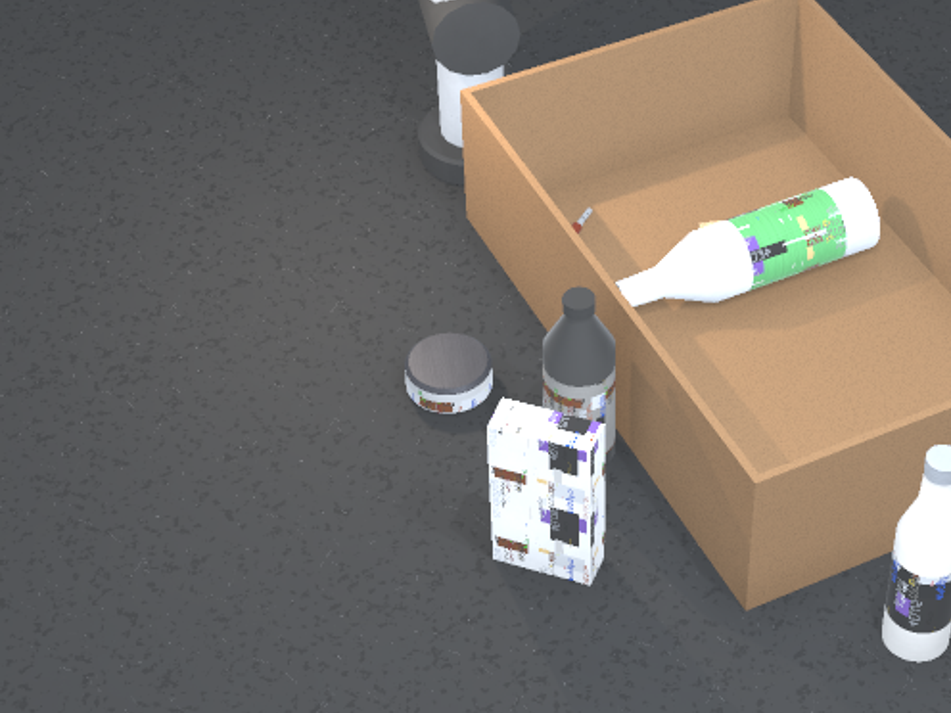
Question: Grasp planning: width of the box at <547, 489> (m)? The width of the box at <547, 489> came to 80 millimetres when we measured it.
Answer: 0.08

